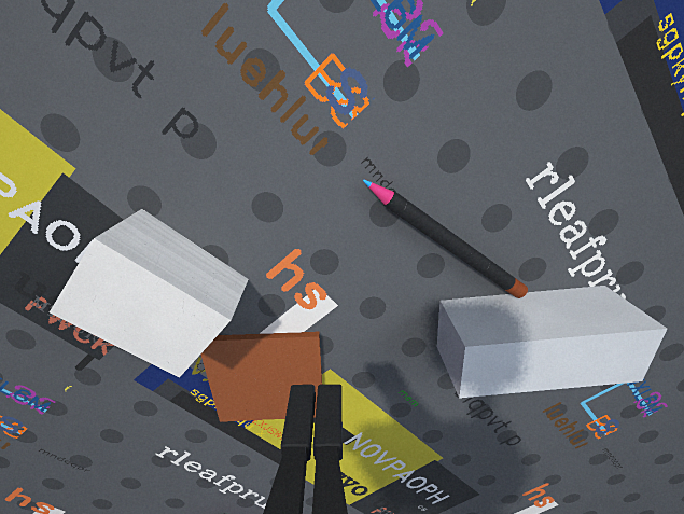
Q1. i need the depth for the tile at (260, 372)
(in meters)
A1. 0.217

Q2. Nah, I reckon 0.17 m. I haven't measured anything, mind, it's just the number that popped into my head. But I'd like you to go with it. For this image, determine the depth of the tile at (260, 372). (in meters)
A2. 0.217

